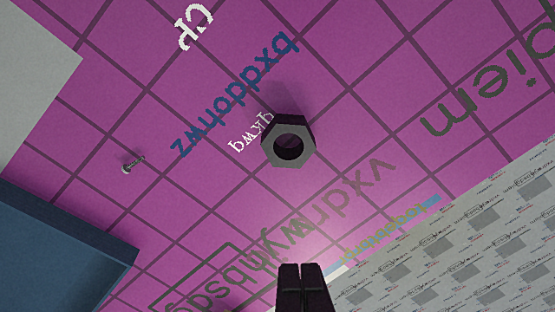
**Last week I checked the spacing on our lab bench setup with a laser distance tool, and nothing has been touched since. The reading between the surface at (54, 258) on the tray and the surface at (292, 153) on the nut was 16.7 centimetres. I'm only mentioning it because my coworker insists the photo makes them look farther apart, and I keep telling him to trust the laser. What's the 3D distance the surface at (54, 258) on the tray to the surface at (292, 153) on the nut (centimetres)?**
16.7

